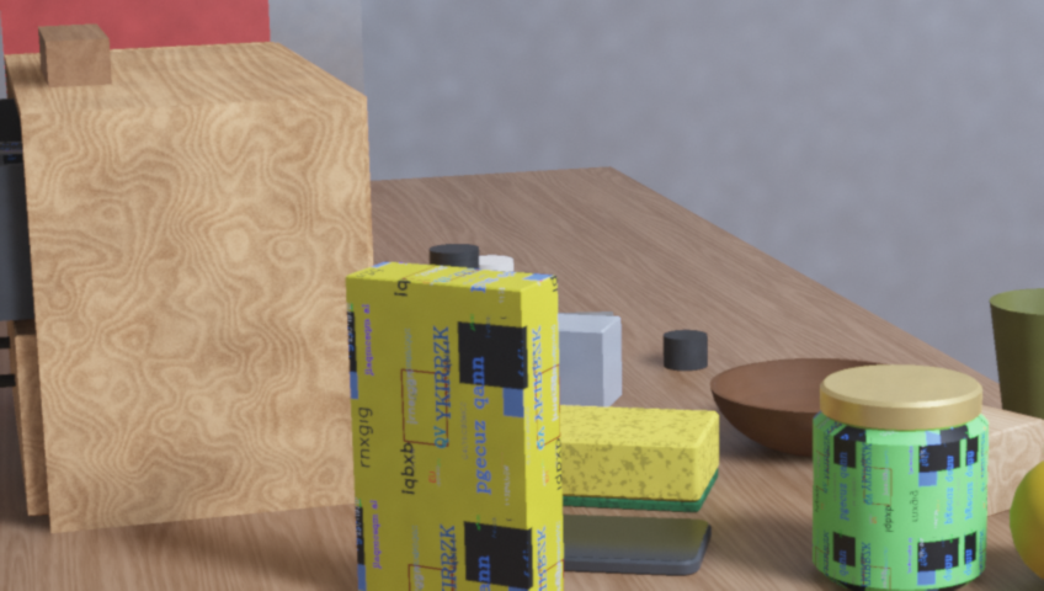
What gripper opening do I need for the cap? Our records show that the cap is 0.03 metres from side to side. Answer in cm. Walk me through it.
True size = 3.0 cm (from the question)
There's nothing to calculate: the width is 3.0 cm.
